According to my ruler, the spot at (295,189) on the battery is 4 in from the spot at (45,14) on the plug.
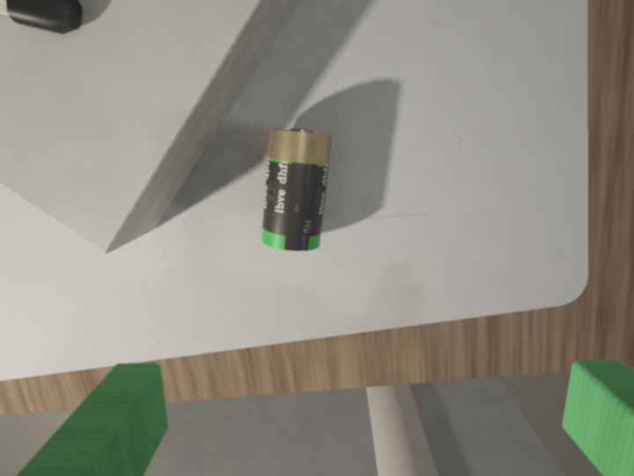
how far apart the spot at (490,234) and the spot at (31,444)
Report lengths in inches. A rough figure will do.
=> 48 in.
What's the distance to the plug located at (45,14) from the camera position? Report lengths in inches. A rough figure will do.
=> 5 in.
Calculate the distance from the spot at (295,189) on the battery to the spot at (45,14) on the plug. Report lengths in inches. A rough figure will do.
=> 4 in.
